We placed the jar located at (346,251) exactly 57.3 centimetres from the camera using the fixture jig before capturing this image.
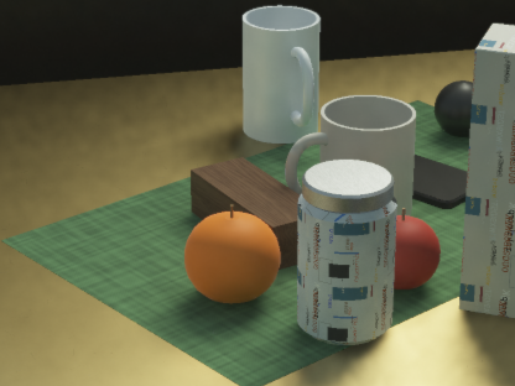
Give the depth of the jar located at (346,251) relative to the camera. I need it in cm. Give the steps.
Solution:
Depth = 57.3 cm (from the question)
So the depth is 57.3 cm.
